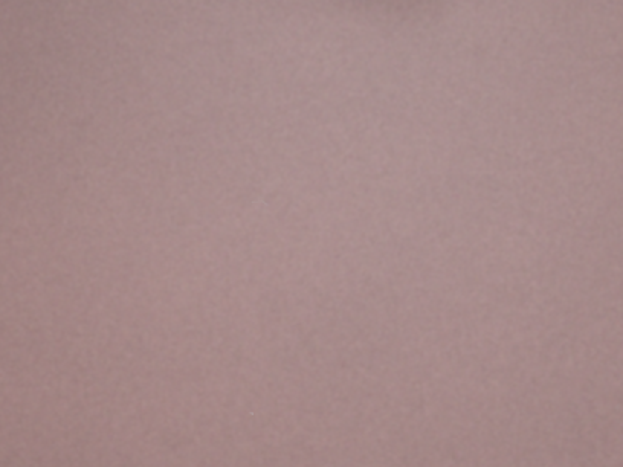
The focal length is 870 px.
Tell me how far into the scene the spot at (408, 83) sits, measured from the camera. I'd estimate 151 mm.
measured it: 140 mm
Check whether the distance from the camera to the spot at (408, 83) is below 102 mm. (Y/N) N
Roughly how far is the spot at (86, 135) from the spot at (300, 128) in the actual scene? I get 35 mm.
